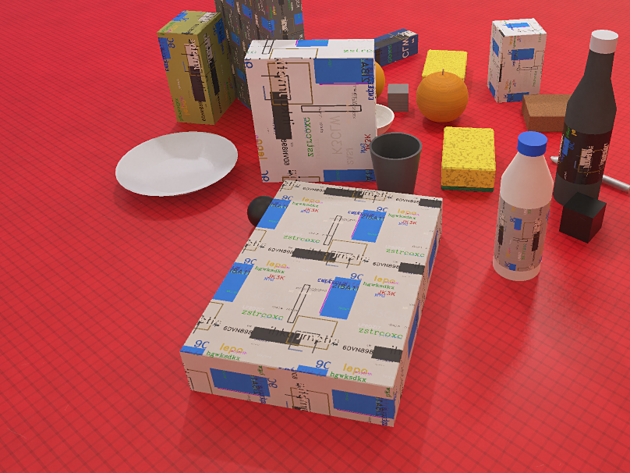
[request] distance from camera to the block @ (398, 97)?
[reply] 1085 mm
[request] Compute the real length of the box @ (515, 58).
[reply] 132 mm
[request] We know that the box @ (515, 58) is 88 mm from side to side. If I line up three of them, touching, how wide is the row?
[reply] 264 mm
